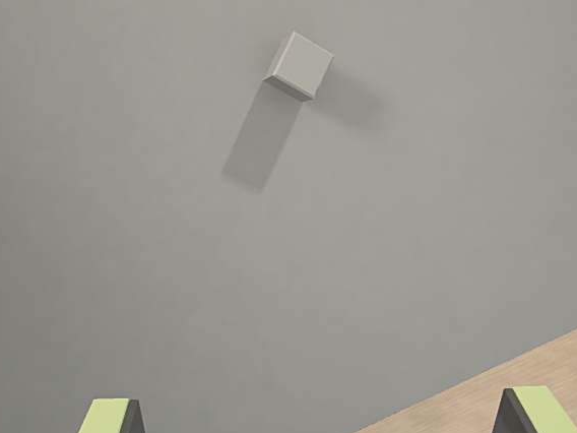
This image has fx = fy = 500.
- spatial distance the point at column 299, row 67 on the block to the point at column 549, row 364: 683 millimetres
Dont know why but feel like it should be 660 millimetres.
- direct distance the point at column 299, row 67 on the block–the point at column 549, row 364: 683 millimetres
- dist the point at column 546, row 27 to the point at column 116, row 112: 316 millimetres
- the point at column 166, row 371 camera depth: 339 millimetres
